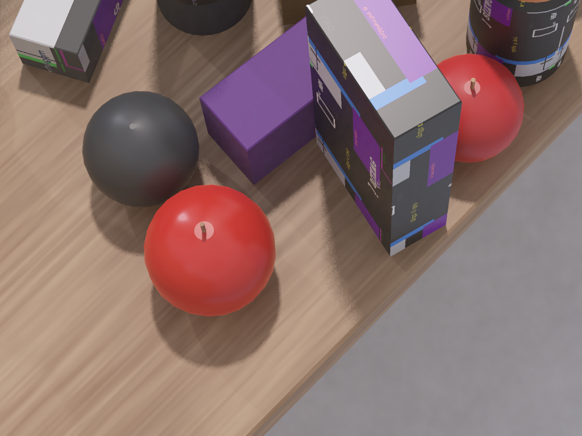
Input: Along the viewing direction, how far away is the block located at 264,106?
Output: Relative to the camera, the block located at 264,106 sits at a depth of 89 cm.
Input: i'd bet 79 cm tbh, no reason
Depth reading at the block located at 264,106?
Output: The depth of the block located at 264,106 is 89 cm.
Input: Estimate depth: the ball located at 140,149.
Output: Along the camera's viewing axis, the ball located at 140,149 is 87.4 cm out.
